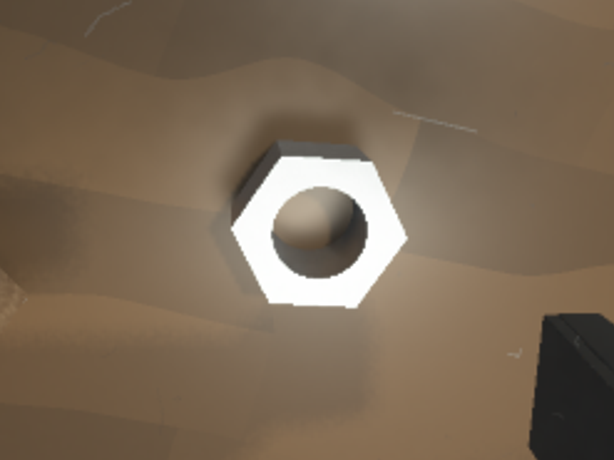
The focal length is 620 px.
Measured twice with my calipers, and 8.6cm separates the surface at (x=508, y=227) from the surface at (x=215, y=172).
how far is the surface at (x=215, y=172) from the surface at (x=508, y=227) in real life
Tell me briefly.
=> It comes to 8.6cm.
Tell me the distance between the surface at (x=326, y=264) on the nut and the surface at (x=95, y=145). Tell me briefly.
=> I get 7cm.
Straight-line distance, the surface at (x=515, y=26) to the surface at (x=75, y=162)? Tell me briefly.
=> 12.5cm
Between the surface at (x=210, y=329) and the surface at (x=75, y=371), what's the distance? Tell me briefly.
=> 4.1cm
